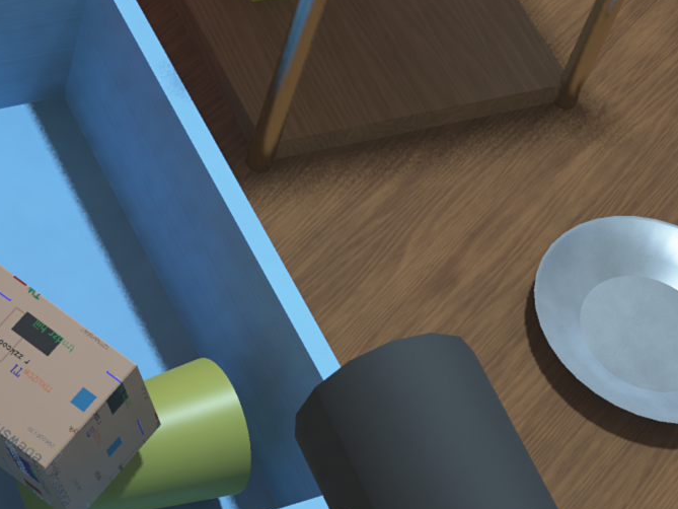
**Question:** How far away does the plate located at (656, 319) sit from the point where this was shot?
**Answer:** About 147.1 cm.

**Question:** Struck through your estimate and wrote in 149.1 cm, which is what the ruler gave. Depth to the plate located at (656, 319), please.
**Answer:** Based on your figure, 149.1 cm.

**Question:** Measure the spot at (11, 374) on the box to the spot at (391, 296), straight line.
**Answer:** It comes to 34.4 cm.

